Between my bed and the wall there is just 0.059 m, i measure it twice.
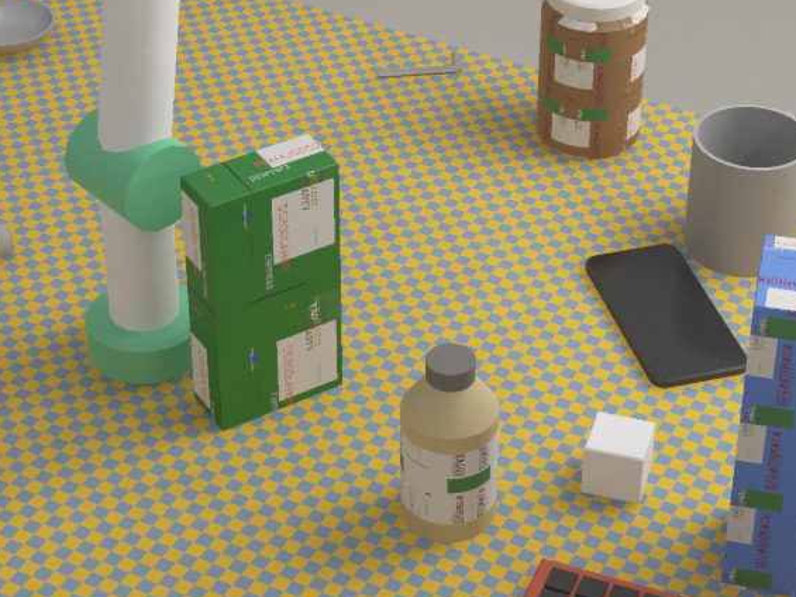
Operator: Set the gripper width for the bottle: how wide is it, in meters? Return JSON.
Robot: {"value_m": 0.06}
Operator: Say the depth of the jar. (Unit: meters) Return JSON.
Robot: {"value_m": 1.63}
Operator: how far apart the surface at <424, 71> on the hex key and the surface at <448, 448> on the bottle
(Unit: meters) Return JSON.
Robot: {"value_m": 0.54}
